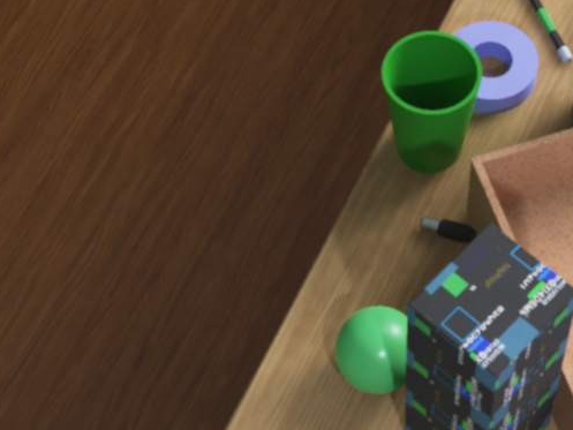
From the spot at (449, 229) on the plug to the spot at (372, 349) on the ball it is 13 centimeters.
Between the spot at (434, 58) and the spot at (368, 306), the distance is 18 centimeters.
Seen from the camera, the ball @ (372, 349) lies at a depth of 104 centimeters.
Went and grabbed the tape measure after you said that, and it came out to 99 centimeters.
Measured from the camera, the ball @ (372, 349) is 99 centimeters away.
